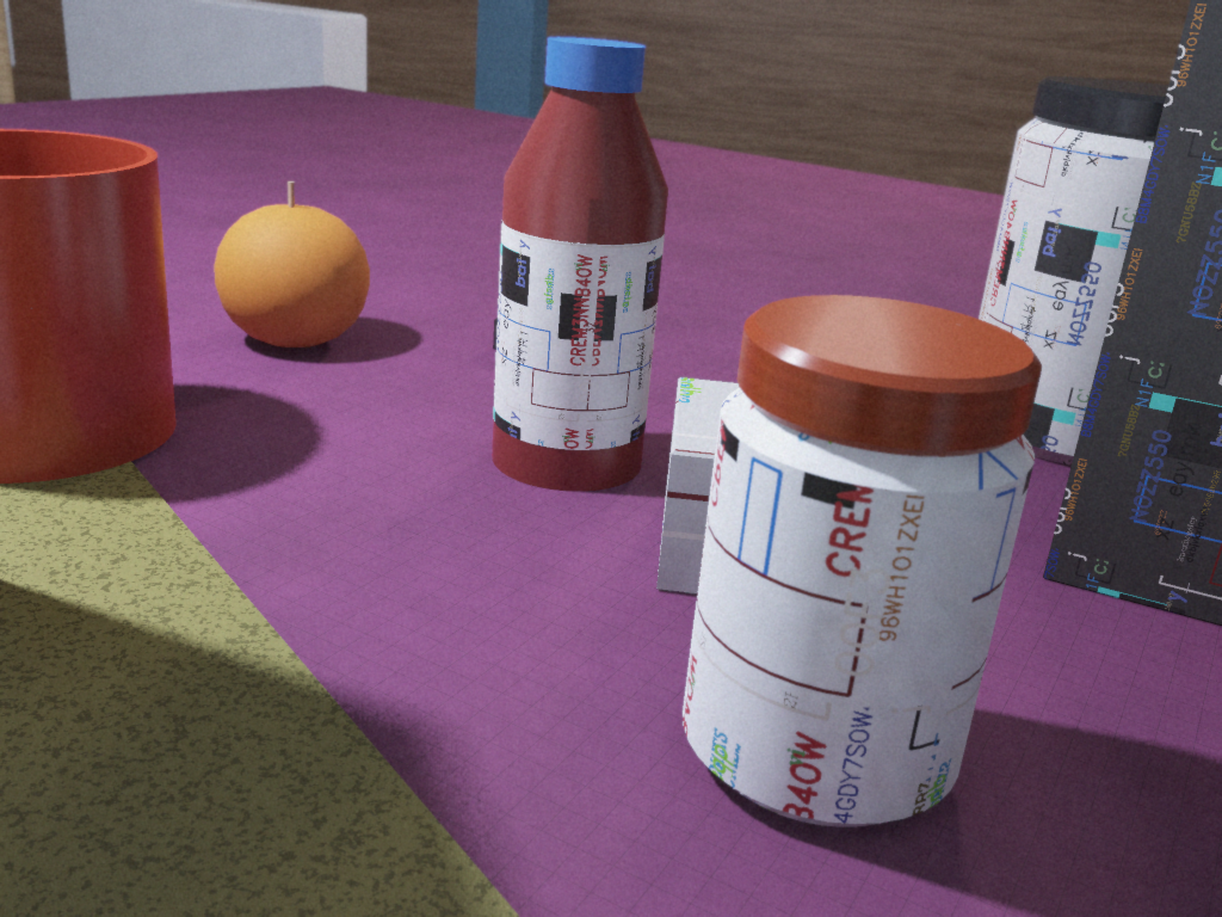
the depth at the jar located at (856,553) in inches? 8.4 inches
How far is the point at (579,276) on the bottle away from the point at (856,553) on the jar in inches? 6.8 inches
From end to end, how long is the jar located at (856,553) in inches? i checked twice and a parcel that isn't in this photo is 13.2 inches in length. 4.3 inches
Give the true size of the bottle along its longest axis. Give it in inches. 5.5 inches
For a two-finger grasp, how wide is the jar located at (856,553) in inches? 2.3 inches
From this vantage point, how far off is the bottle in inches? 14.1 inches
